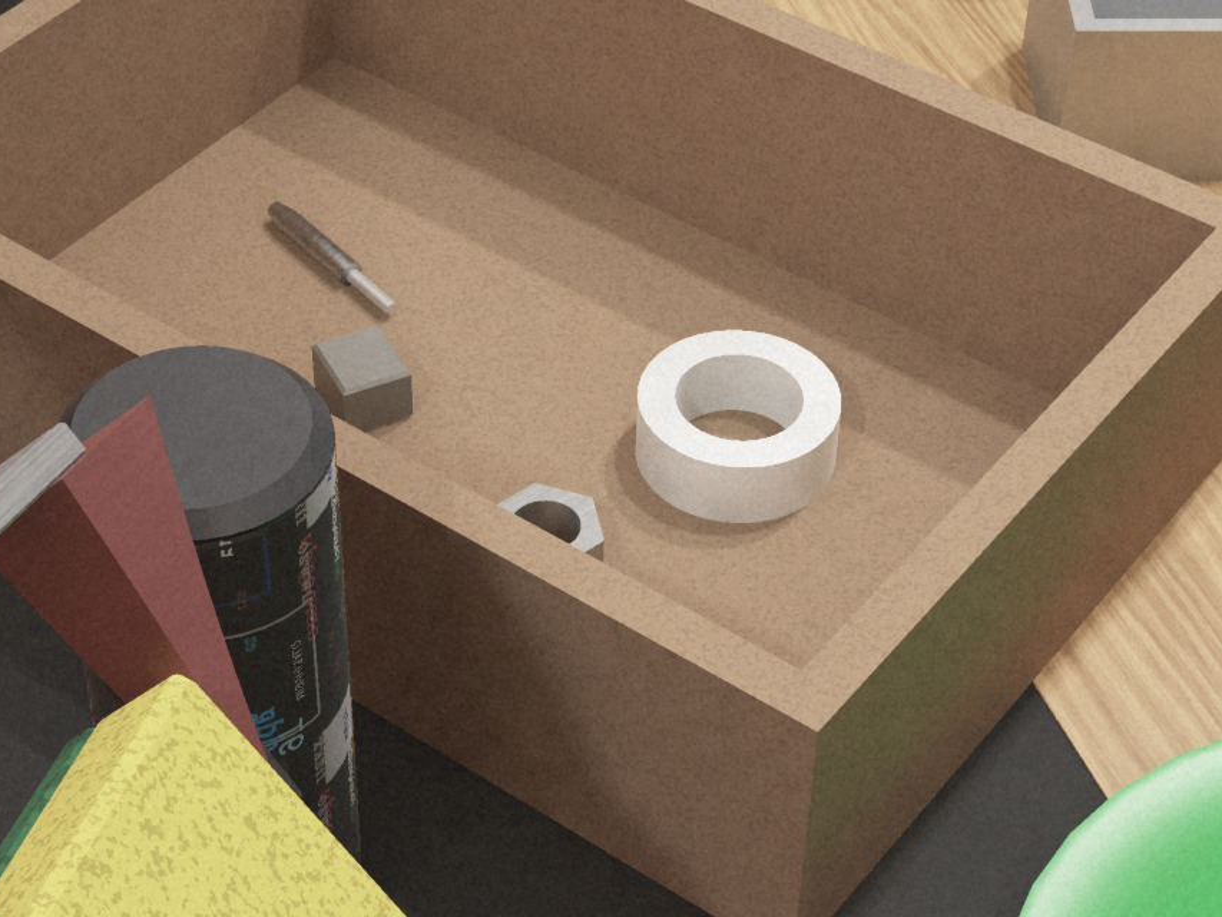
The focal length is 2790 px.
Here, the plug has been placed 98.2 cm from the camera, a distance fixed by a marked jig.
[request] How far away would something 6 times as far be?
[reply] That would be 589.2 cm.
